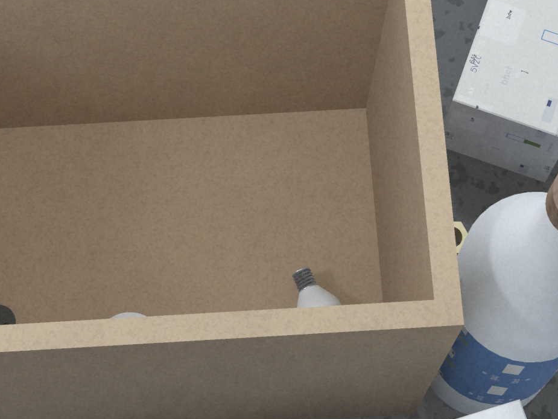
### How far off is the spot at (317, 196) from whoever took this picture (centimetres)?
Maybe 100.6cm.

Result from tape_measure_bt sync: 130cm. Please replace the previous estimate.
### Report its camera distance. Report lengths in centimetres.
130cm.

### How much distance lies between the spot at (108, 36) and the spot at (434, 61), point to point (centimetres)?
24.5cm

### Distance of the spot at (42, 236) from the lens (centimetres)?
Depth: 128.5cm.

